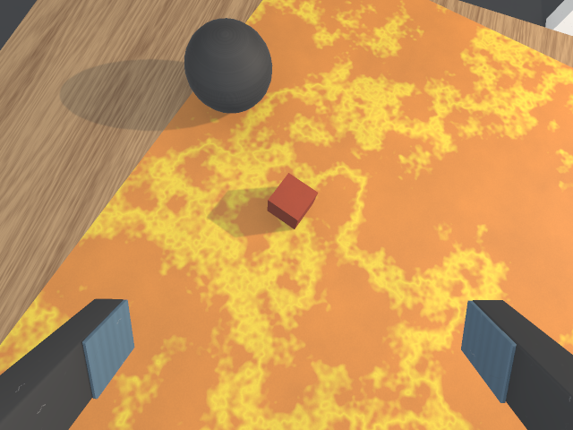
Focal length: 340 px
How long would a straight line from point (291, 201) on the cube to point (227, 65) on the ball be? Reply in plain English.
That's roughly 8.7 cm.
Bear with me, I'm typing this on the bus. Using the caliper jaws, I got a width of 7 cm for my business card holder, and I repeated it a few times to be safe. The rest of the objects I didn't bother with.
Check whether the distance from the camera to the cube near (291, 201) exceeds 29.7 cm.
No
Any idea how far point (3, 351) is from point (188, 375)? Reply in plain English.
The distance is about 10.5 cm.
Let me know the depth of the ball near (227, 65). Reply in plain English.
Around 19.5 cm.
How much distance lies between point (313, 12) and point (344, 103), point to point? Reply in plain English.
It's about 8.7 cm.
